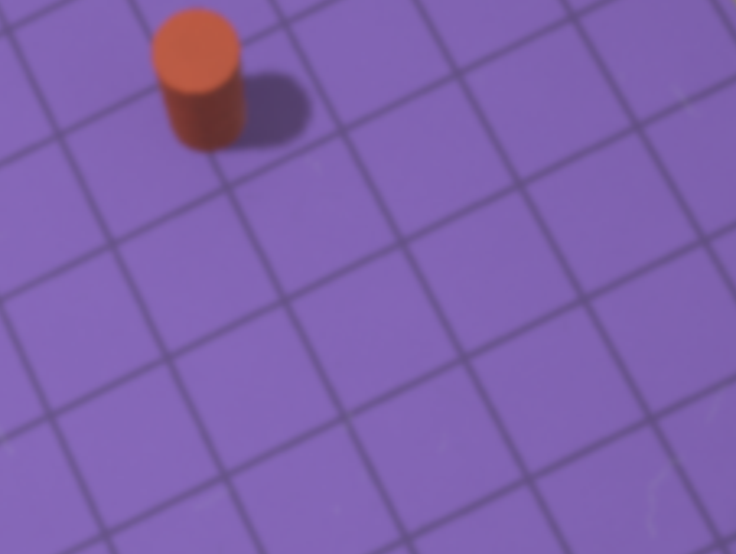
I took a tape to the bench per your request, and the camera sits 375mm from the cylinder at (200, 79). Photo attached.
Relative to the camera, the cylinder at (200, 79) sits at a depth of 375mm.
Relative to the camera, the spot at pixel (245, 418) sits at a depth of 415mm.
